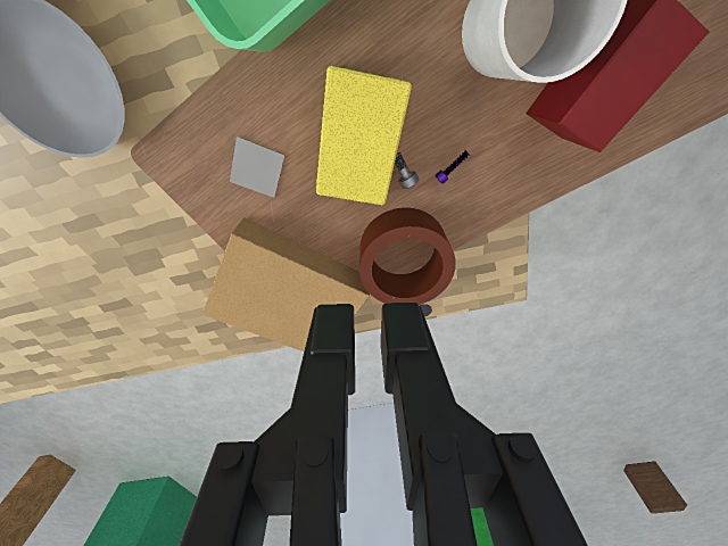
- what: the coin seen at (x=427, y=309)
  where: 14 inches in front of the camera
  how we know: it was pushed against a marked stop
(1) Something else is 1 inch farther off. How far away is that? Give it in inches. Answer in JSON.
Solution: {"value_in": 15}
